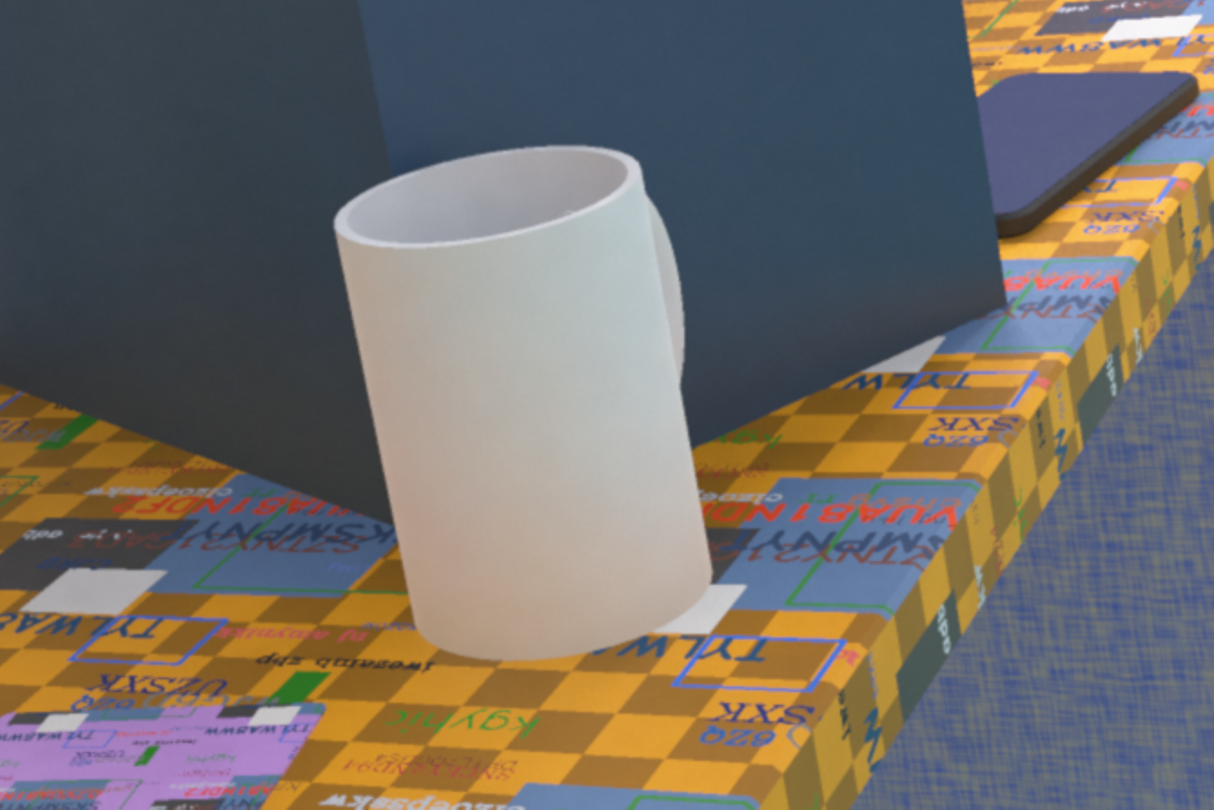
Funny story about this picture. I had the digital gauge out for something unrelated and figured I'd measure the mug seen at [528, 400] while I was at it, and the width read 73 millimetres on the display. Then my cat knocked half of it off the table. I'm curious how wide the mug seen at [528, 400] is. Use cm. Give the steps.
Actual size = 7.3 cm (your figure)
No estimate is needed, so the answer is 7.3 cm.
